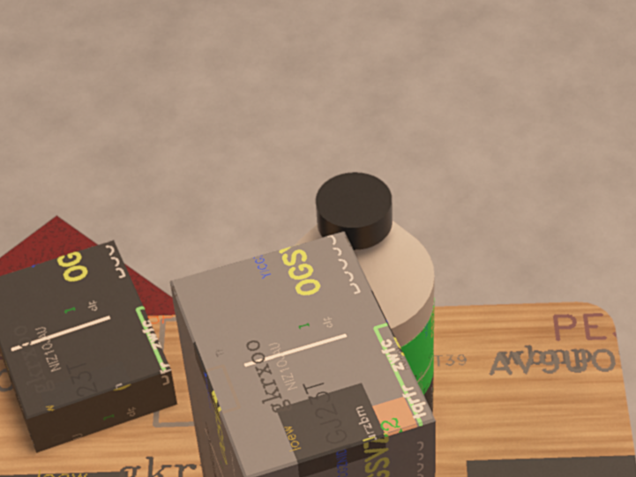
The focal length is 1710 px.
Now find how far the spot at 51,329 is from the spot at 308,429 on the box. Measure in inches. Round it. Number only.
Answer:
10
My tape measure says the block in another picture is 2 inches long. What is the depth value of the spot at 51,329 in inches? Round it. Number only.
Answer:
31
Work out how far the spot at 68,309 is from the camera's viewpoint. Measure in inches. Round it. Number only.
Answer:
31
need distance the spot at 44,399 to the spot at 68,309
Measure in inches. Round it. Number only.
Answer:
2
